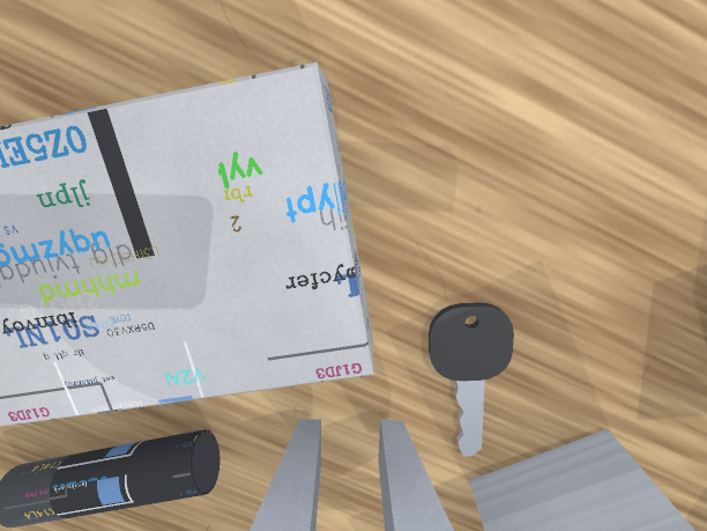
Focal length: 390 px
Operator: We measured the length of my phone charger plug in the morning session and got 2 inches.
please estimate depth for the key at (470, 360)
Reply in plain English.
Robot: The camera is separated from the key at (470, 360) by 5 inches.
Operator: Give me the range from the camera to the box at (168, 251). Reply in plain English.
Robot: The box at (168, 251) is at a depth of 3 inches.
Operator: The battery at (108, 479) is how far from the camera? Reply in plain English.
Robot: The camera is separated from the battery at (108, 479) by 5 inches.
